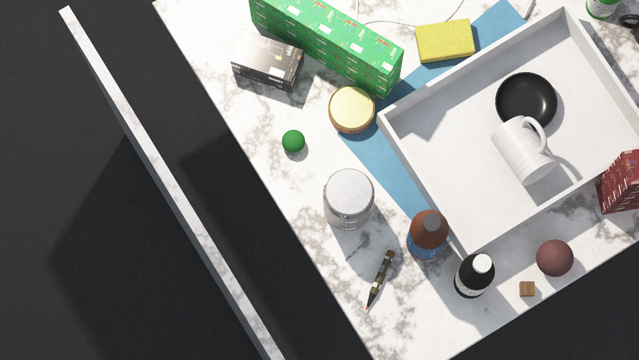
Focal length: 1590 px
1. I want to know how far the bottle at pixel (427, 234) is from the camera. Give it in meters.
Close to 2.68m.
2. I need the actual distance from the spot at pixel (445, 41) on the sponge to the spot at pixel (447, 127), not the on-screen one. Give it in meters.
~0.16m
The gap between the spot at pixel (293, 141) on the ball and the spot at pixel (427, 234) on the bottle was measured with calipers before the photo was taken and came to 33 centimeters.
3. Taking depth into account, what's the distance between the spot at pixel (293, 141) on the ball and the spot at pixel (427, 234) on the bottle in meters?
According to the information above, 0.33m.
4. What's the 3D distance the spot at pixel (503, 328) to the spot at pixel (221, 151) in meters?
Straight line: 0.76m.
